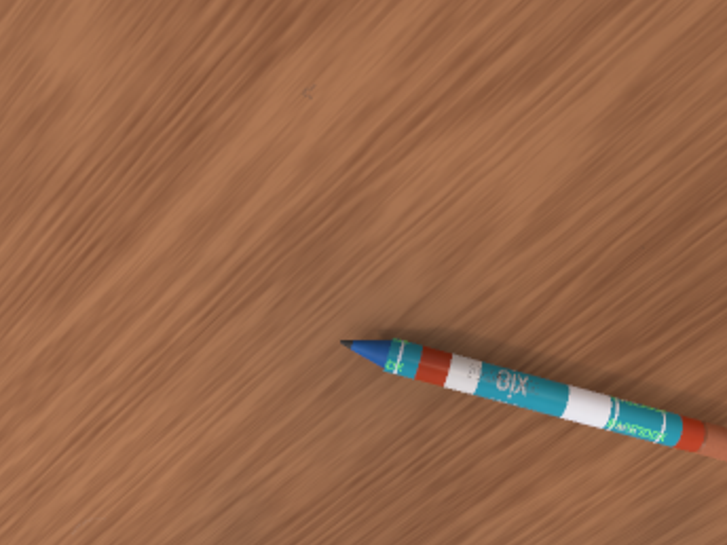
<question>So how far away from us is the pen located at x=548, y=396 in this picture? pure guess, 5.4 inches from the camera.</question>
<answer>5.6 inches</answer>
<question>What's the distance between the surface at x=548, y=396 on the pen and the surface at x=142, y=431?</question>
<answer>4.4 inches</answer>
